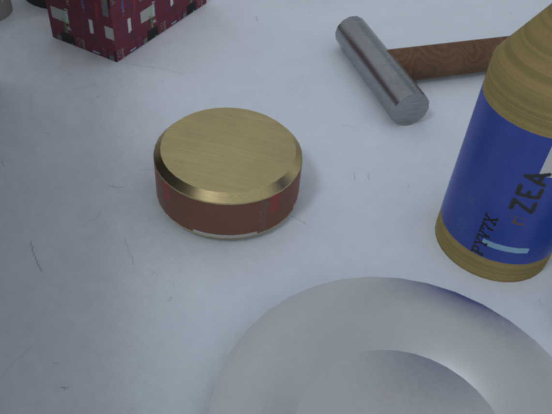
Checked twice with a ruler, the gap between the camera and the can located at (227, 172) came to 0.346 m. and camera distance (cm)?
34.6 cm

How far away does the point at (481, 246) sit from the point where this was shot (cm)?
33.7 cm

